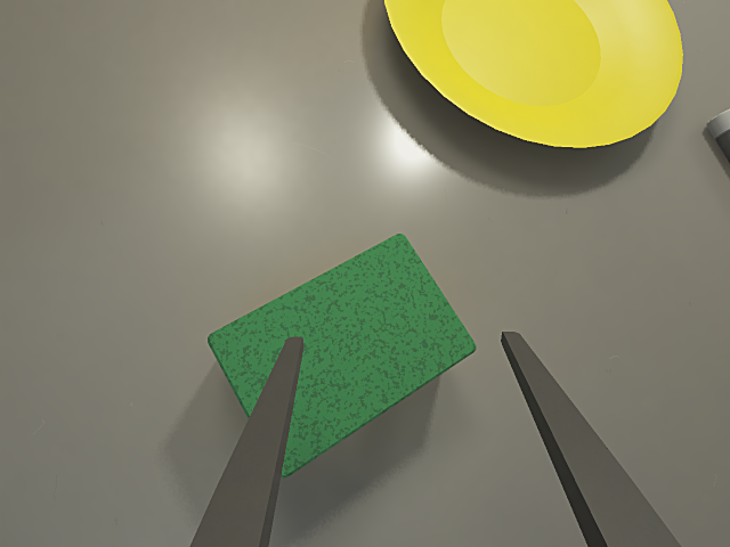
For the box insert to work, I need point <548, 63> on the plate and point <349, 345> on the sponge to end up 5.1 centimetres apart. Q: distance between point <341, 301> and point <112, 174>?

roughly 13.6 centimetres

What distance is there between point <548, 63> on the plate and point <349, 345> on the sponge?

Roughly 23.1 centimetres in a straight line.

